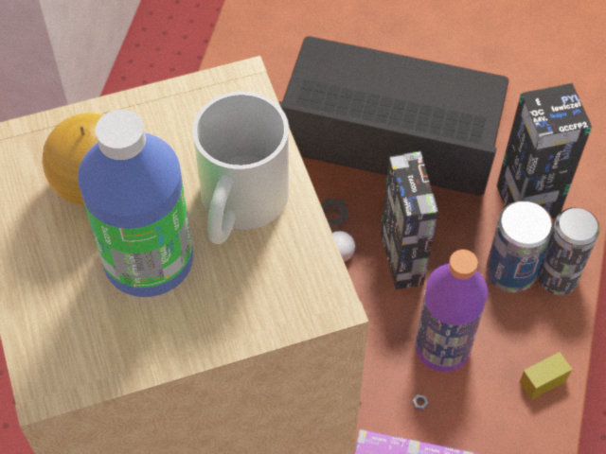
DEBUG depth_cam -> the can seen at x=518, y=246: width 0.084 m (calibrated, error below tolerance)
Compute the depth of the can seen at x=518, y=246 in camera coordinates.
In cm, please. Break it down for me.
Real span ≈ 8.4 cm (given)
Endpoints: (492, 239), (543, 254)
Span in the image = √((543 - 492)² + (254 - 239)²) = 53 px
Focal length ≈ 1160 px
Distance from the camera = focal length × real span / span in the image = 1160 × 8.4 / 53 = 183.8 cm
